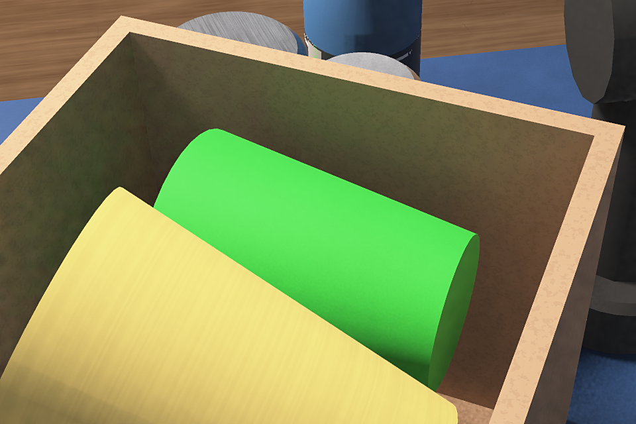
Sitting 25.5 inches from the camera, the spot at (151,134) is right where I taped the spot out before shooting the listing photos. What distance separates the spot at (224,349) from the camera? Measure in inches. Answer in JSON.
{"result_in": 15.3}
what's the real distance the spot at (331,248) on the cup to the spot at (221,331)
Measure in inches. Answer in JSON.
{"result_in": 4.7}
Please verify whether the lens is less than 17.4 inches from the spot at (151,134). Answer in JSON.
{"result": false}
